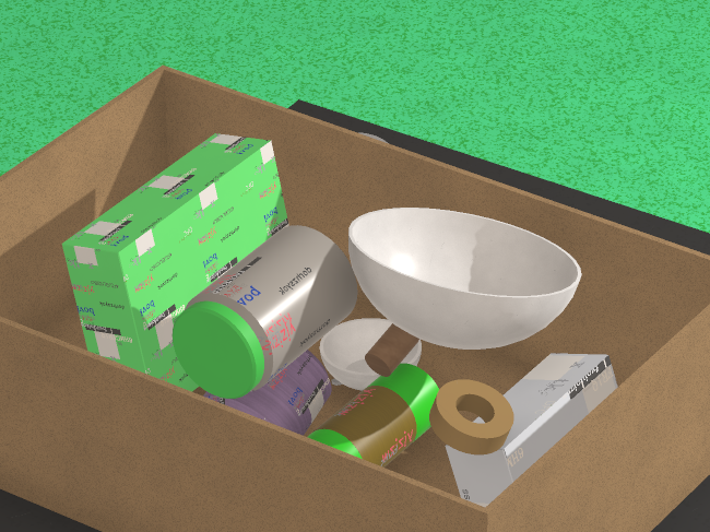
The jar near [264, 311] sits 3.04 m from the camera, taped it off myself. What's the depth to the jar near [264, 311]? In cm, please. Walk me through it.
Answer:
Depth ~ 304.0 cm (your figure)
Answer: 304.0 cm
